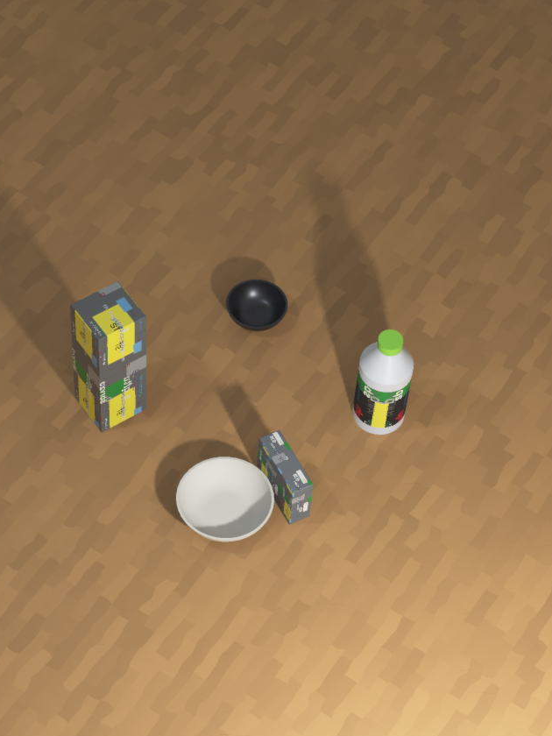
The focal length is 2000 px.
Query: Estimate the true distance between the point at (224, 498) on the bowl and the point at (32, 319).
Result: 0.36m.
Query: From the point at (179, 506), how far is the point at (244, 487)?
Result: 0.09m.
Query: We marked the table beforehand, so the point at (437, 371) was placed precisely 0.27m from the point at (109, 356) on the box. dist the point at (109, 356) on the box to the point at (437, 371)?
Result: 0.27m.
